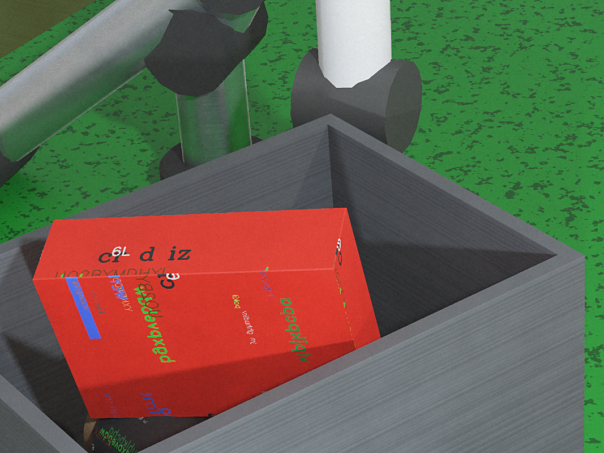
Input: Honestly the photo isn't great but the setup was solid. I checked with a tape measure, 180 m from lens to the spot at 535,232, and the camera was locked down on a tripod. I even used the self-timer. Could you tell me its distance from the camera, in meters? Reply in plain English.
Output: About 1.43 m, going by the photo. Is 180 m a typo?
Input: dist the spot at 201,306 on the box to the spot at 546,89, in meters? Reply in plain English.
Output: It comes to 0.86 m.
